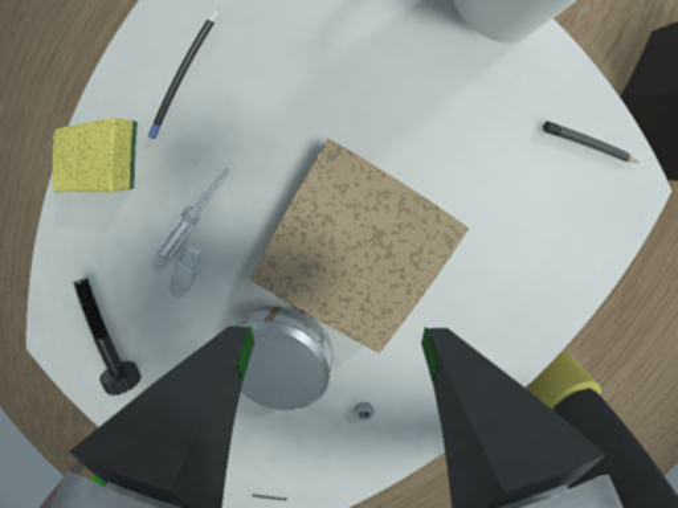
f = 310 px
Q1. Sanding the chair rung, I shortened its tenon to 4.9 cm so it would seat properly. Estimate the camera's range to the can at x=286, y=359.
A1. 21.2 cm

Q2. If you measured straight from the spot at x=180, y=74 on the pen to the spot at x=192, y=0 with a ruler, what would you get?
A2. 7.6 cm

